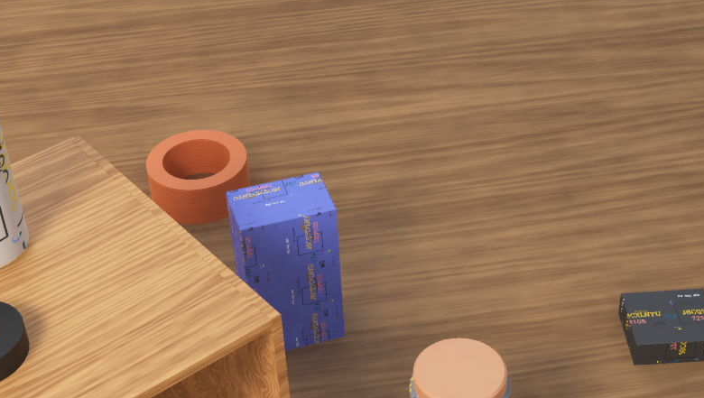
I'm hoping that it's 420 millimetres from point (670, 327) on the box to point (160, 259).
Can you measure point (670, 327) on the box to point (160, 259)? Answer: Roughly 524 millimetres.
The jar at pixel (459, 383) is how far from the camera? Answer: Roughly 982 millimetres.
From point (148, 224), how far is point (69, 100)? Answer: Roughly 688 millimetres.
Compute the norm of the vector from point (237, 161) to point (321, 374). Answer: Roughly 303 millimetres.
